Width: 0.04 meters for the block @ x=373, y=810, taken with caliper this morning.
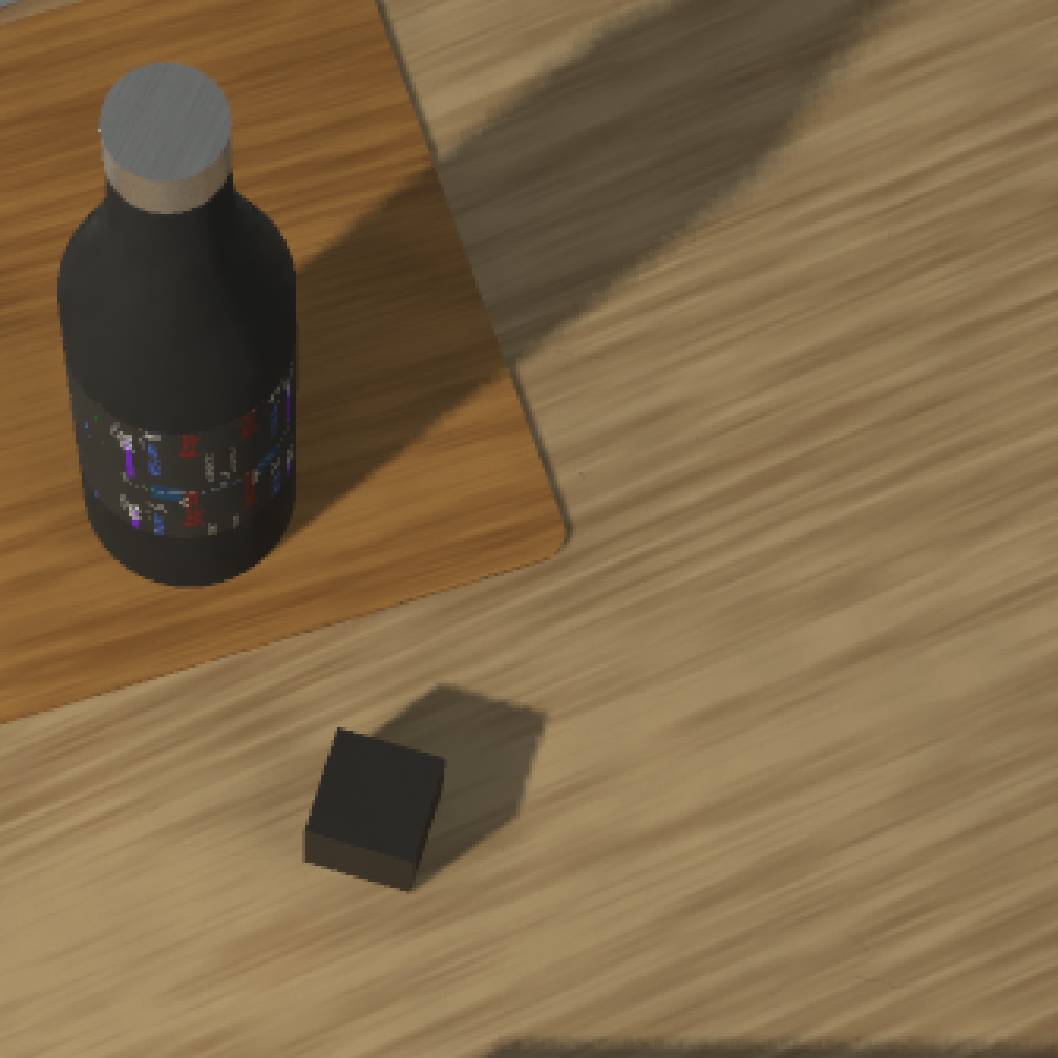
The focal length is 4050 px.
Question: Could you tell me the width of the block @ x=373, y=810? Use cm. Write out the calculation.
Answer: Physical span = 4.0 cm, as given
Answer: 4.0 cm
